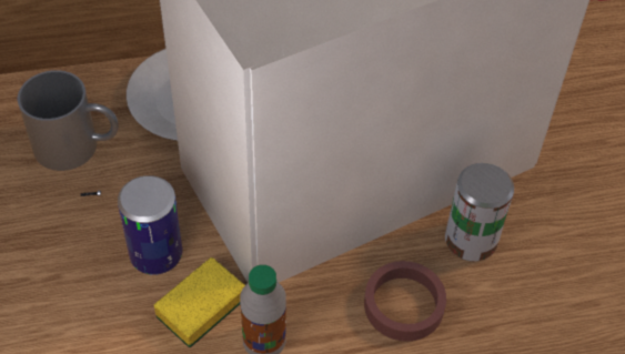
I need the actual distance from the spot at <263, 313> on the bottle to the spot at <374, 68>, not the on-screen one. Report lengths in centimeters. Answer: 29.2 cm.
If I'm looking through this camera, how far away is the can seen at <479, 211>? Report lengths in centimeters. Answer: 117.1 cm.
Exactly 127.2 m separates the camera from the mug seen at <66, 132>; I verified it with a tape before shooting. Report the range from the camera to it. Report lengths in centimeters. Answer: It looks closer to 127.2 cm, so I'd double-check that 127.2 m.
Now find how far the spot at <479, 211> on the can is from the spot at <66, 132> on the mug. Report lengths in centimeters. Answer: 52.3 cm.
